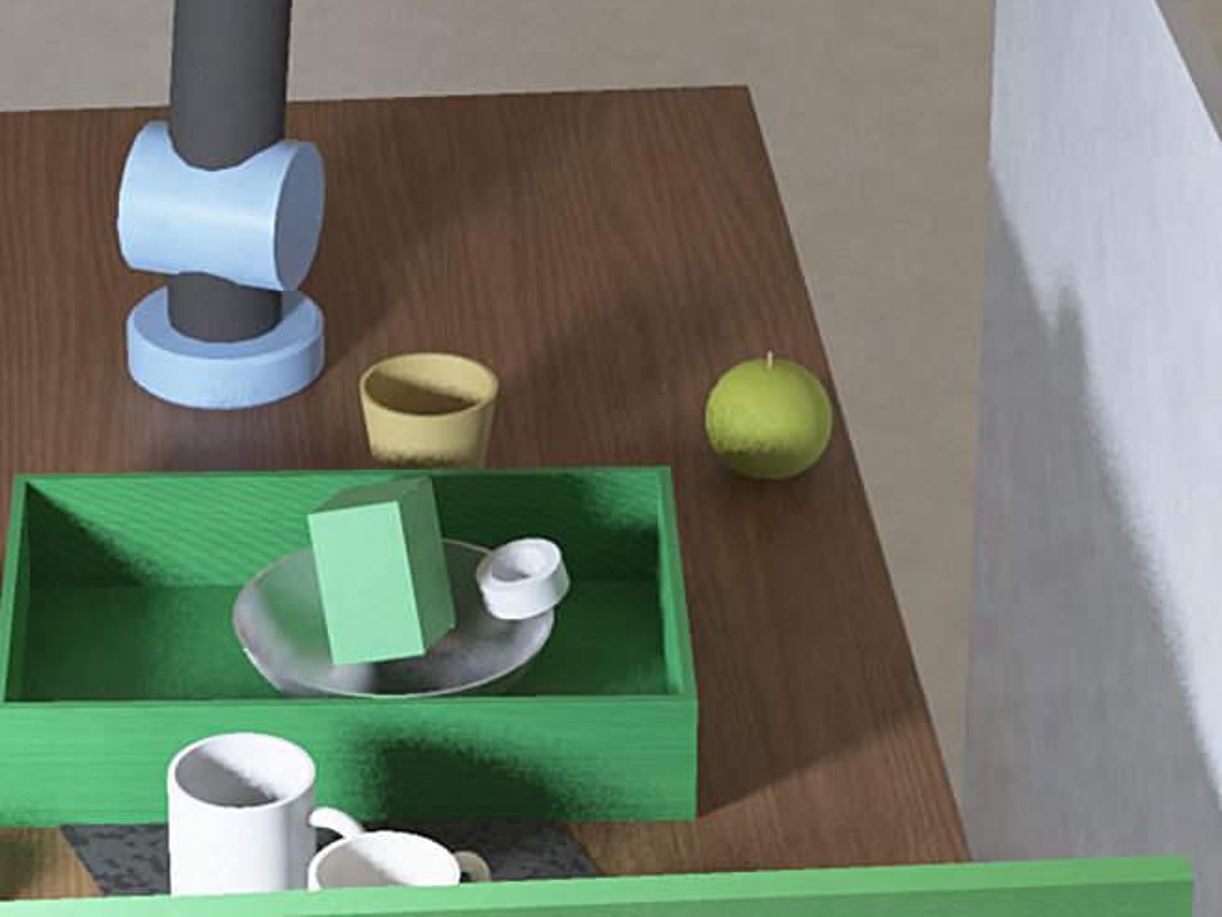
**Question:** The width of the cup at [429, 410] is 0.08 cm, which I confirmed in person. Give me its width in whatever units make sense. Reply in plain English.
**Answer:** That 0.08 cm doesn't fit this picture. I'd estimate 0.08 metres.

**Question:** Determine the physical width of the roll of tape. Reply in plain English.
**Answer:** Maybe 0.05 metres.

